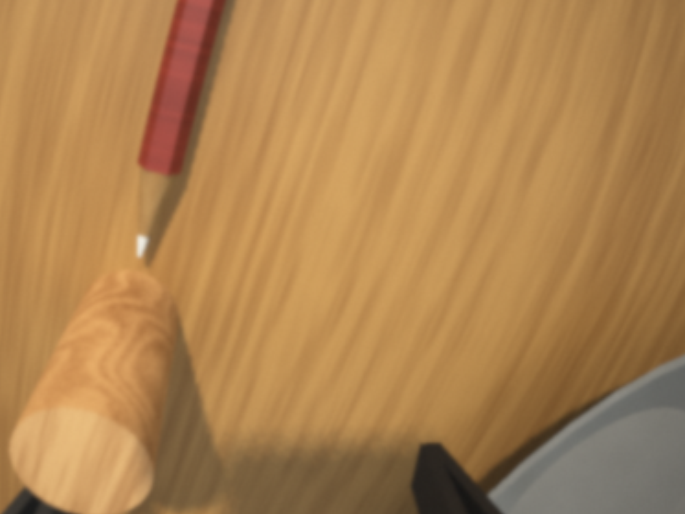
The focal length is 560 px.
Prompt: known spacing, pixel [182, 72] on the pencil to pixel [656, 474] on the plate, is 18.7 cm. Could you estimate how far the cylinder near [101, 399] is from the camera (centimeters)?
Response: 6.9 cm.

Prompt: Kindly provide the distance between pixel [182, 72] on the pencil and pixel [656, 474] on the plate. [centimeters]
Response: 18.7 cm.

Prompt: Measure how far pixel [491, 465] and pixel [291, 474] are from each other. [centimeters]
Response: 5.7 cm.

